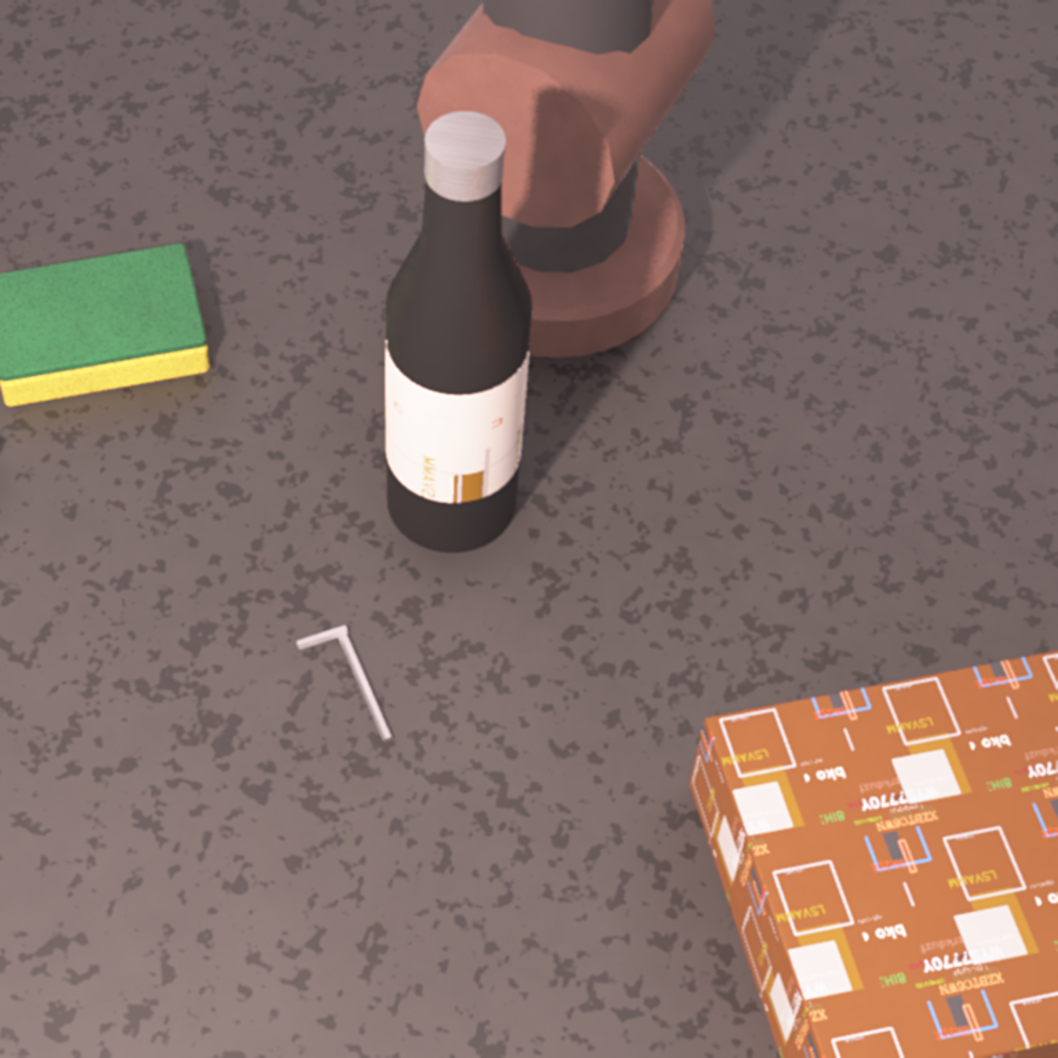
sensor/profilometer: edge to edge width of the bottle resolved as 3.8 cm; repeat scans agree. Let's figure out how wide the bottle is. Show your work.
Actual size = 3.8 cm (given)
No estimate is needed, so the answer is 3.8 cm.
